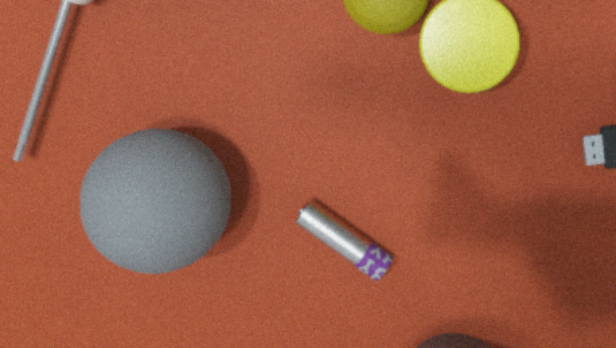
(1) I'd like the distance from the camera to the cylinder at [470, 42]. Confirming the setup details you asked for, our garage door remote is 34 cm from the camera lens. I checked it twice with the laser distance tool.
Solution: Looks like 33.3 cm.
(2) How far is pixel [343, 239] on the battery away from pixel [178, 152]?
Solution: Straight line: 9 cm.
